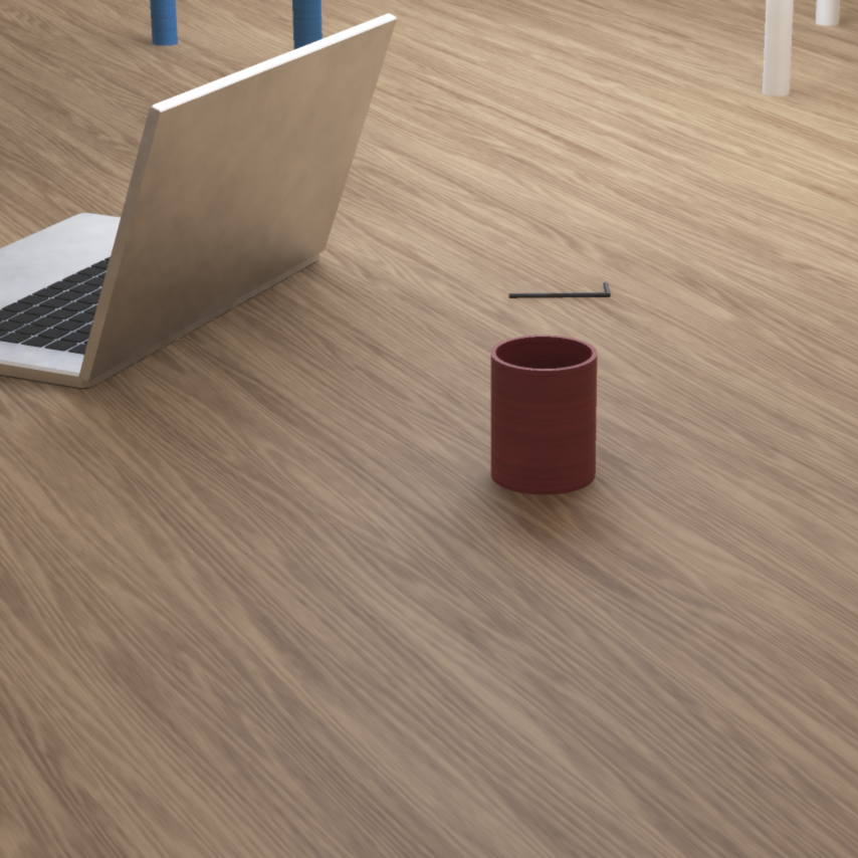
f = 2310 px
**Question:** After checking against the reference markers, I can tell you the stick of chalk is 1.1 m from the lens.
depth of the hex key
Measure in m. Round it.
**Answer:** Roughly 1.8 m.

